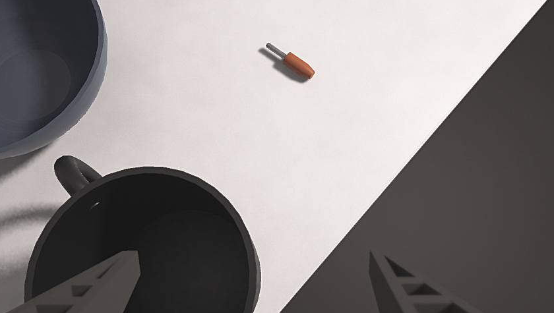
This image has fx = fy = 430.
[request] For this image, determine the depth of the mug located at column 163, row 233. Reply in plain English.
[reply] Roughly 272 mm from the viewpoint.
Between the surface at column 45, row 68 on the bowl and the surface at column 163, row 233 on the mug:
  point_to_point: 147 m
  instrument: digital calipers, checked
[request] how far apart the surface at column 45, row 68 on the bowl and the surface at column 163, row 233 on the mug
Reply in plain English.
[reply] It looks closer to 147 mm, so I'd double-check that 147 m.
